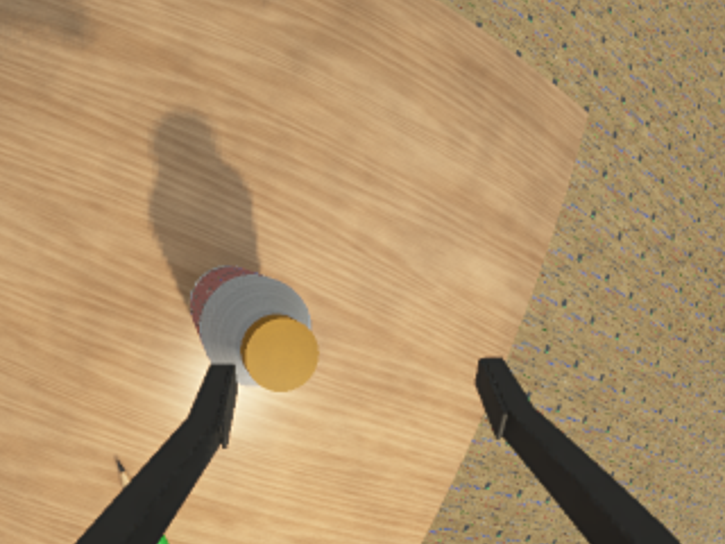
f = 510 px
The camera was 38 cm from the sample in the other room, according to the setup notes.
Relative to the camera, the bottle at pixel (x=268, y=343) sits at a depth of 20 cm.
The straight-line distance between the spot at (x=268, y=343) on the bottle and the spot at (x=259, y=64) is 25 cm.
